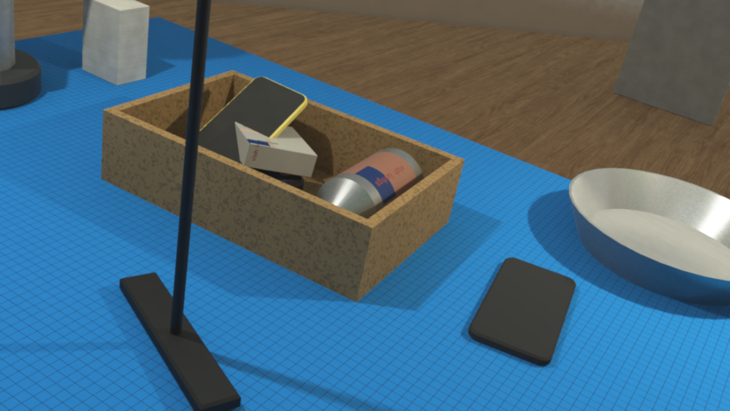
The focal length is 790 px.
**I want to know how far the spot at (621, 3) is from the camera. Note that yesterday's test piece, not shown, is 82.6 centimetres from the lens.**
about 456.5 centimetres

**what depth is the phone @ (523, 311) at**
about 69.9 centimetres

